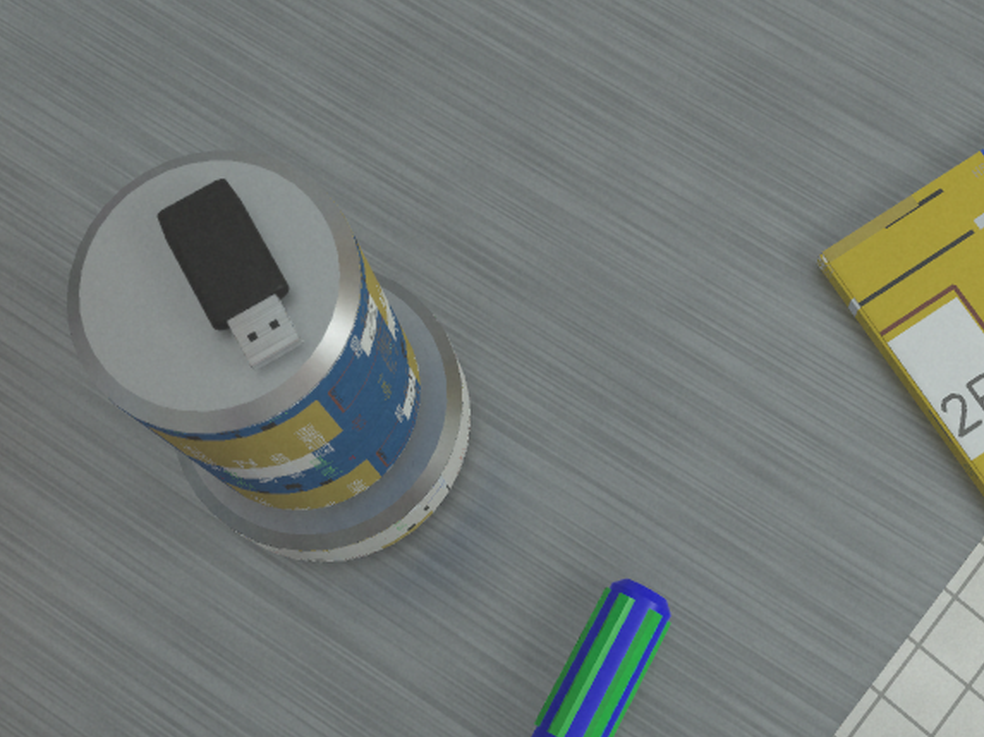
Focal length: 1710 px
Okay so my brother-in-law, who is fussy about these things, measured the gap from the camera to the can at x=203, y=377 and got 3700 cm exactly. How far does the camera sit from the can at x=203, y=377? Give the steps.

3700 cm can't be right, so I'll go by the picture.
Actual size ≈ 6.4 cm
Opposite edges: (170, 444), (339, 208)
Apparent size = √((339 − 170)² + (444 − 208)²) = 290 px
Depth = focal length × actual size / apparent size = 1710 × 6.4 / 290 = 37.7 cm
